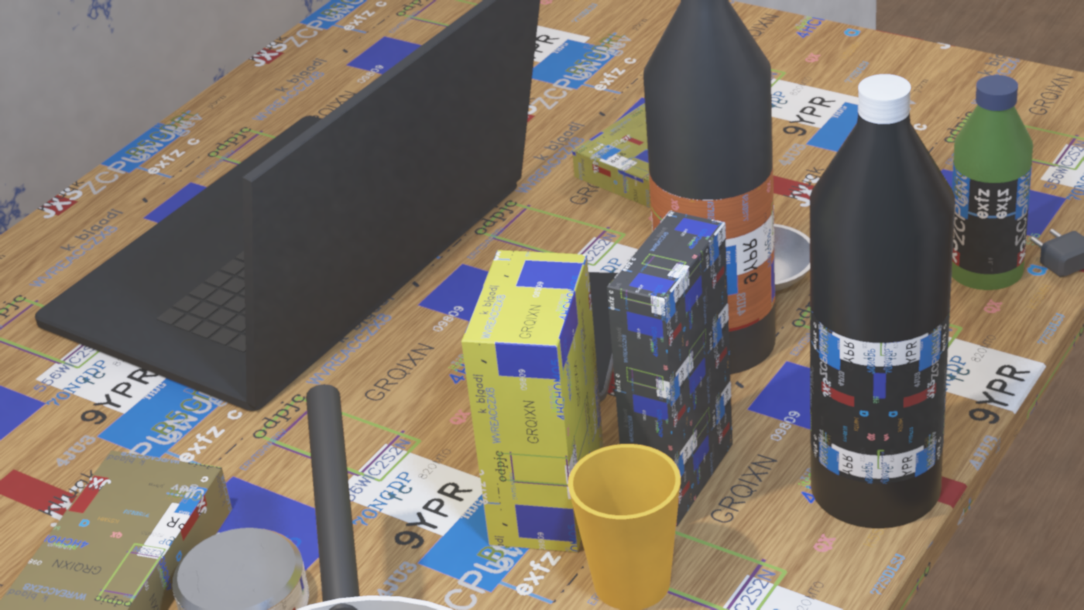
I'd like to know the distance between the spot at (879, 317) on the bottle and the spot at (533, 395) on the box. My estimate is 220 millimetres.
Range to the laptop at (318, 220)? Maybe 1386 millimetres.
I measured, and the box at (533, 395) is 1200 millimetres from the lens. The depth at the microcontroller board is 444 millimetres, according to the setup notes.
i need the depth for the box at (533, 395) It's 1200 millimetres away.
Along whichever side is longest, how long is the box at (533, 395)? 198 millimetres.
